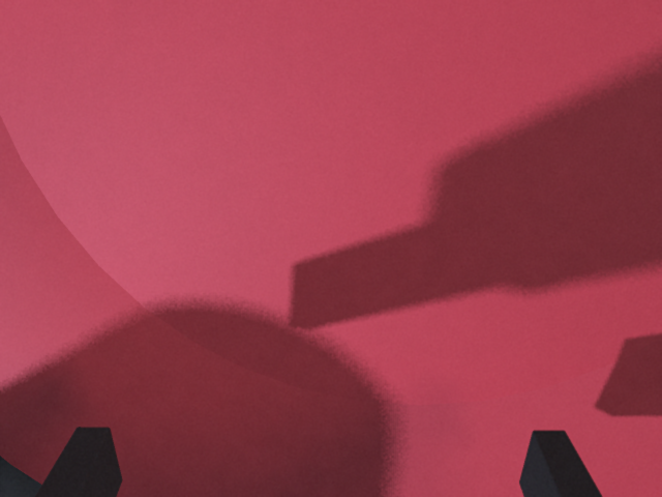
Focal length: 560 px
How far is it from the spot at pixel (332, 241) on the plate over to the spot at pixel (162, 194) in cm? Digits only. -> 3.4
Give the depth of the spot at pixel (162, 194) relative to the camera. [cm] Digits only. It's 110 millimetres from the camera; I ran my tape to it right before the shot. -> 11
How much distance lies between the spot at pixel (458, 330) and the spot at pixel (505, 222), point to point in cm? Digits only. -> 2.4
